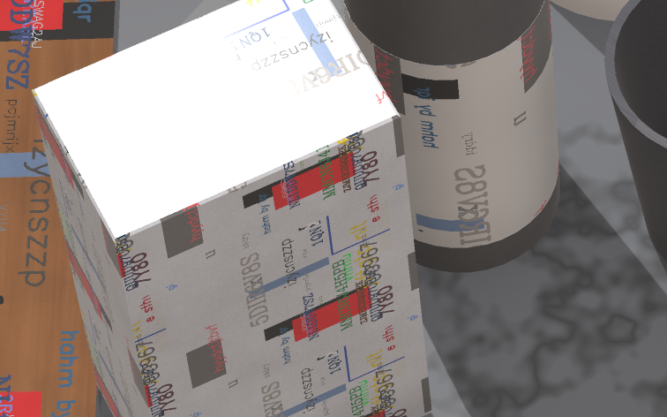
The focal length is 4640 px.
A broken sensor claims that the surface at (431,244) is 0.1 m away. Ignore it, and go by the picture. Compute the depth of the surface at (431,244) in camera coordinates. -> approx. 1.48 m
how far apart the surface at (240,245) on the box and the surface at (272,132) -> approx. 0.04 m
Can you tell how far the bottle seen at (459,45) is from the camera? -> approx. 1.39 m
